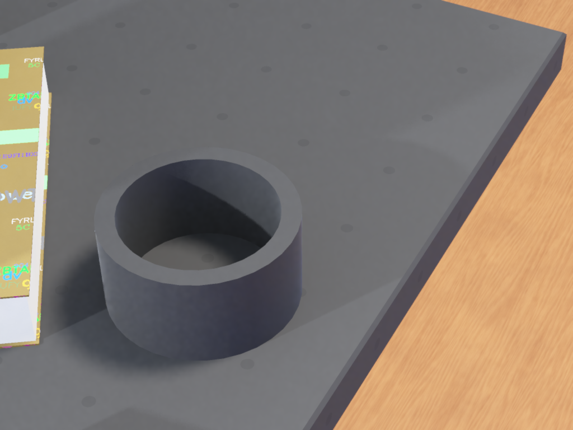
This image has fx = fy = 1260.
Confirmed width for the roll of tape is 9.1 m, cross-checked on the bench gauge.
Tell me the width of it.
That 9.1 m doesn't fit this picture. I'd estimate 9.1 cm.

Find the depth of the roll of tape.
Roughly 54.5 cm from the viewpoint.

